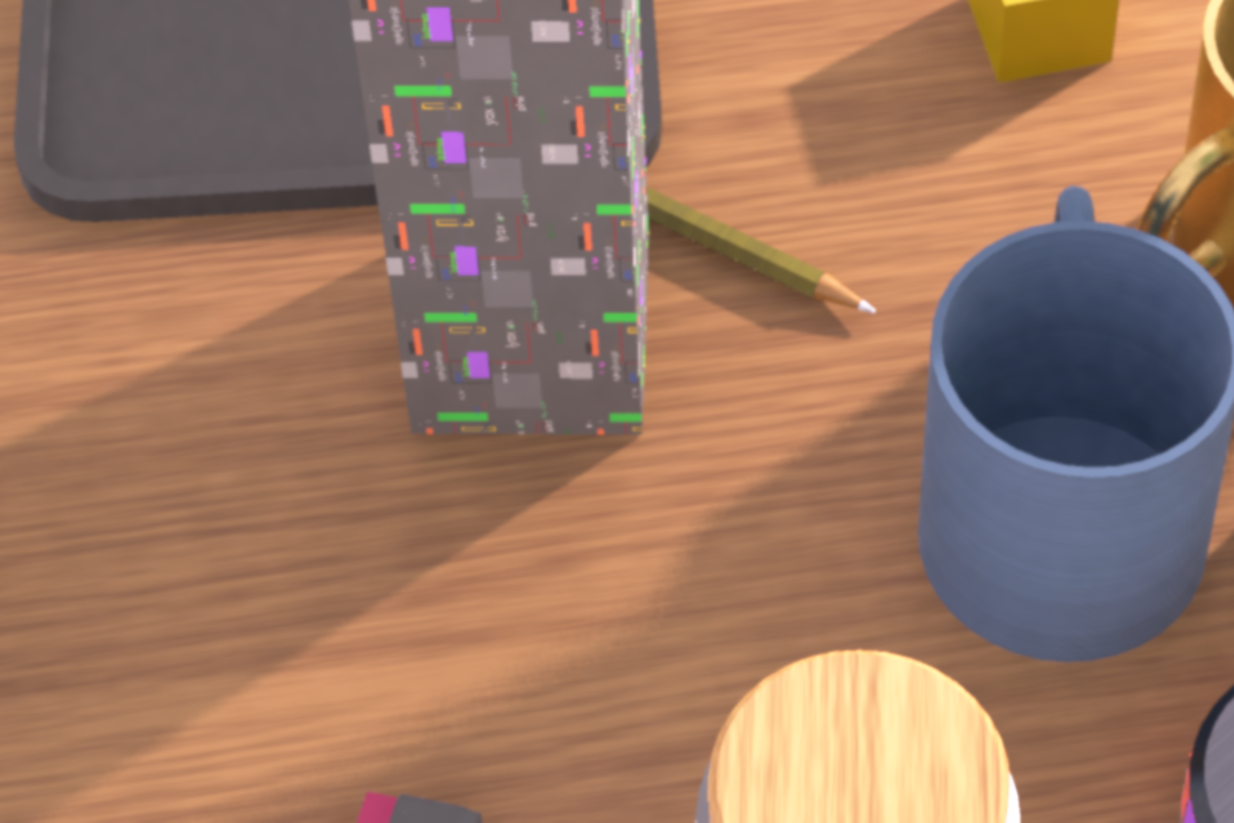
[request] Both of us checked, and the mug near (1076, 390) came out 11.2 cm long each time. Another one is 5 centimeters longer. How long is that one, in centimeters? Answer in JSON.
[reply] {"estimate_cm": 16.2}
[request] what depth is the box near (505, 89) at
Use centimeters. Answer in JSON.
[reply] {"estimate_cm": 82}
